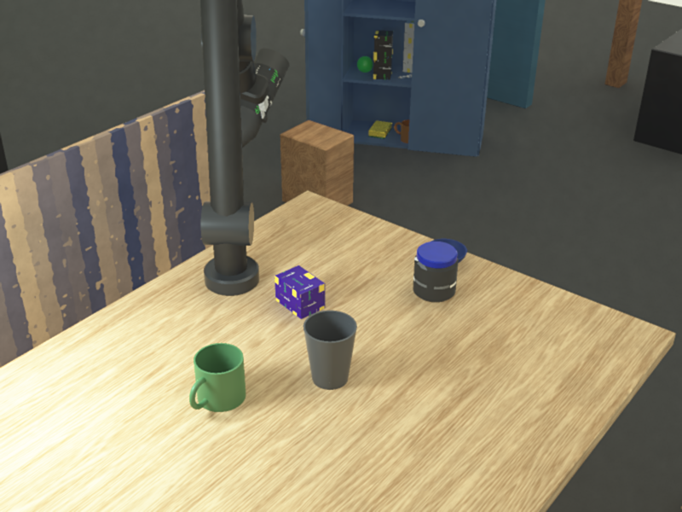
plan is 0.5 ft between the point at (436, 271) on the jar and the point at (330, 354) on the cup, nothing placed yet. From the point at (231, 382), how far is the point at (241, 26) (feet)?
2.1 ft.
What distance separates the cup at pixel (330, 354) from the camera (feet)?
4.8 ft.
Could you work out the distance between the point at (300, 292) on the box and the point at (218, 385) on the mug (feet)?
0.9 ft.
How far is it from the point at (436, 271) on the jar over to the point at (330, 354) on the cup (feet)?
1.1 ft.
